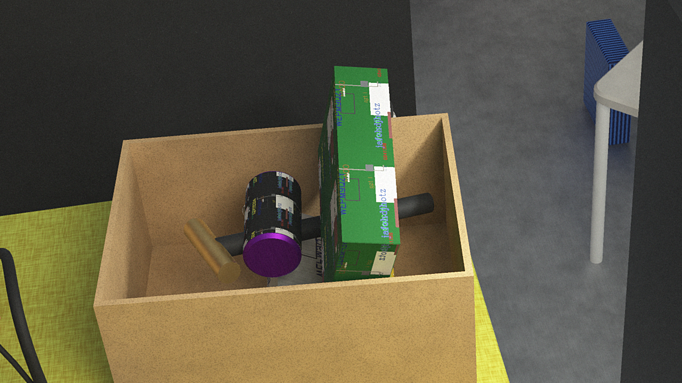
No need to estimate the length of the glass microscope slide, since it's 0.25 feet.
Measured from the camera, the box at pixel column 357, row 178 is 4.5 feet away.
